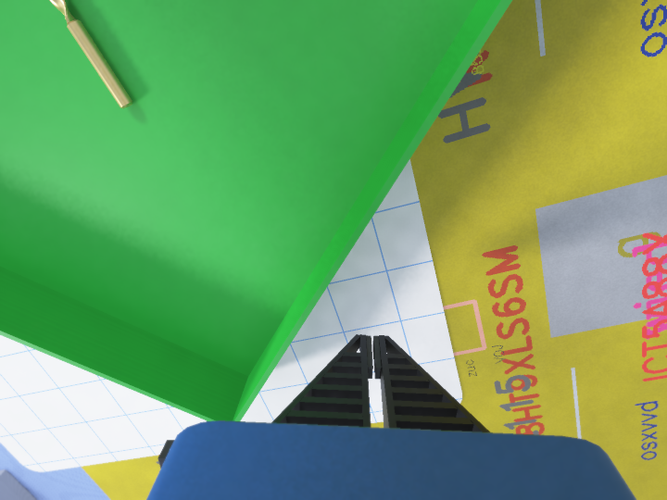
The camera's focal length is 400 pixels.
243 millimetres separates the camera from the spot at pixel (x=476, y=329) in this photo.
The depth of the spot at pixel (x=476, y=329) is 243 millimetres.
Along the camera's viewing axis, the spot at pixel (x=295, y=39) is 175 millimetres out.
